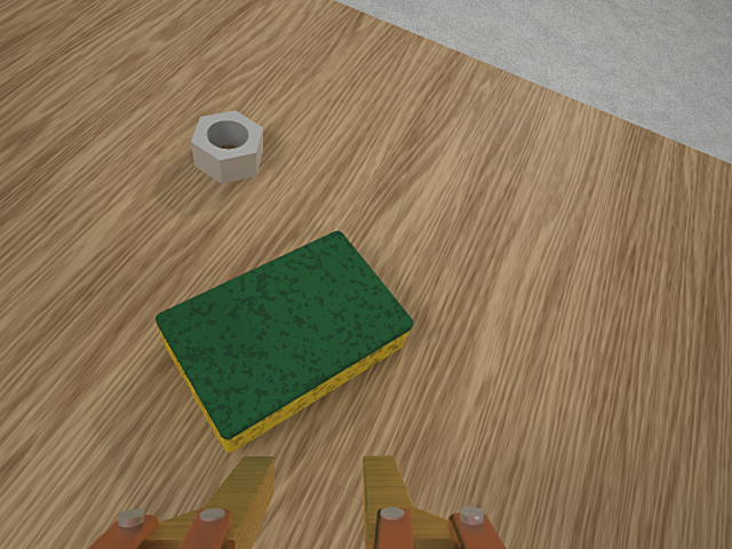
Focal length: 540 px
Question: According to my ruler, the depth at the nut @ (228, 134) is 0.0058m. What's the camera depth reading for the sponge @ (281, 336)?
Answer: 0.252m

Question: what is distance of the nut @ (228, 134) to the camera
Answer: Roughly 0.342m. The 0.0058m figure must have the wrong number or unit.

